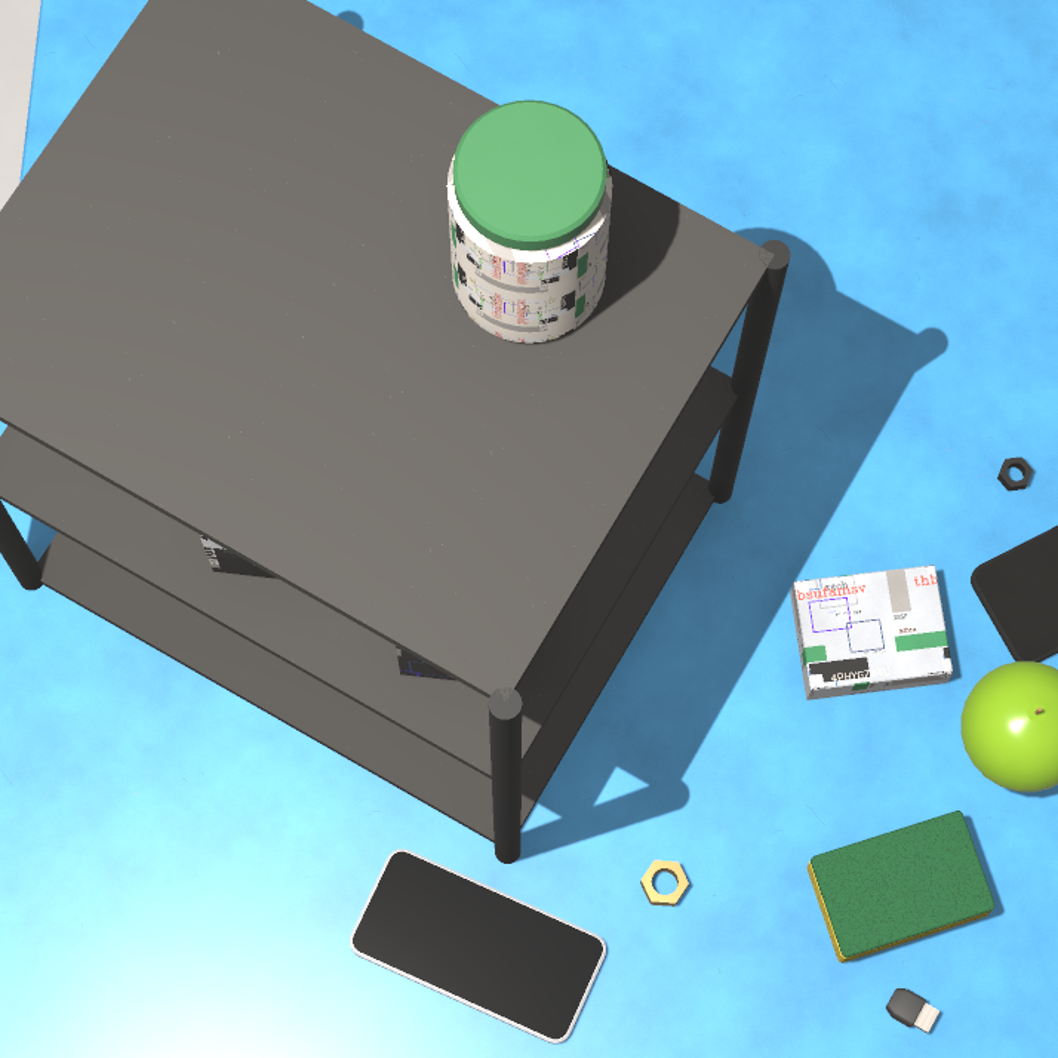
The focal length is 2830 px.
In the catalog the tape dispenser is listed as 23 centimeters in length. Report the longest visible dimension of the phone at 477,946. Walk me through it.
Depth ≈ 172.4 cm
Edges: (369, 896), (587, 995)
Size in pixels = √((587 - 369)² + (995 - 896)²) = 239 px
Actual size = depth · size in pixels / focal length = 172.4 · 239 / 2830 = 14.6 cm
